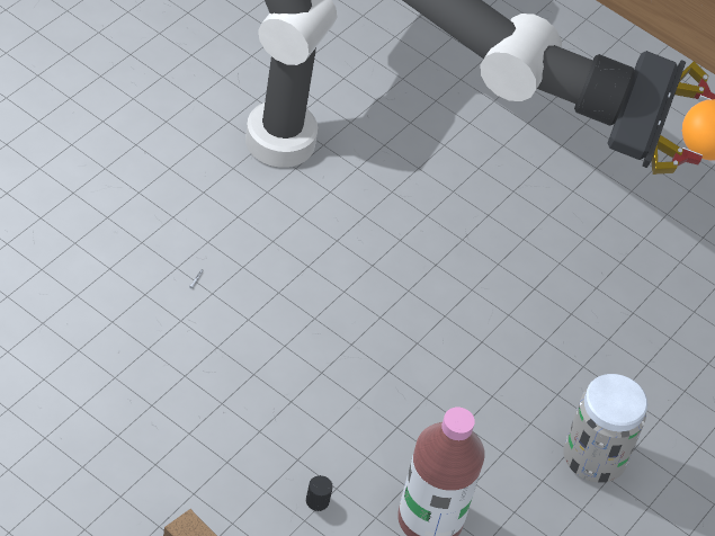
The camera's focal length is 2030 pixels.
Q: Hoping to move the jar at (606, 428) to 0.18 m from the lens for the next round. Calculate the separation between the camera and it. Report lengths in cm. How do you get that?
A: Real size ≈ 12.0 cm
Endpoints: (585, 479), (625, 377)
Size in pixels = √((625 − 585)² + (479 − 377)²) = 110 px
Depth = focal length × real size ÷ size in pixels = 2030 × 12.0 ÷ 110 = 221.5 cm
